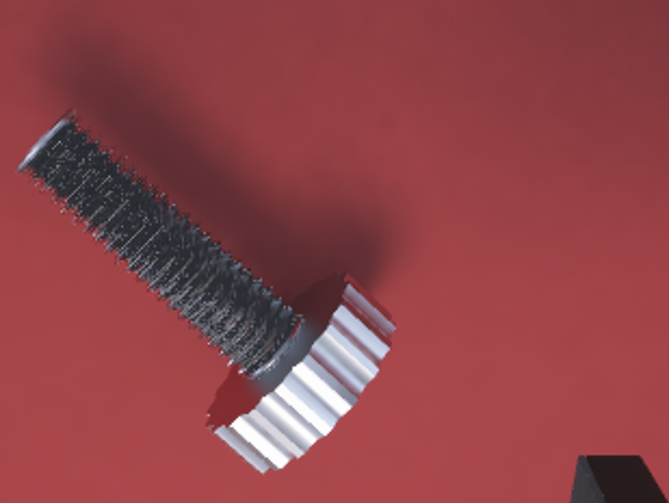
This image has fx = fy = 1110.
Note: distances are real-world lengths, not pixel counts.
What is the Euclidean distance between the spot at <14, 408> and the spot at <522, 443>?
The vector from the spot at <14, 408> to the spot at <522, 443> has a length of 4.2 in.
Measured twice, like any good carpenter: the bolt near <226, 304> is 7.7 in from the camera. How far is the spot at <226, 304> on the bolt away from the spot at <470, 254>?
Between the spot at <226, 304> on the bolt and the spot at <470, 254>, the distance is 2 in.
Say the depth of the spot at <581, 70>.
The spot at <581, 70> is at a depth of 8.1 in.
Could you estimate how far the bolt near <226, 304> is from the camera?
Along the camera's viewing axis, the bolt near <226, 304> is 7.7 in out.
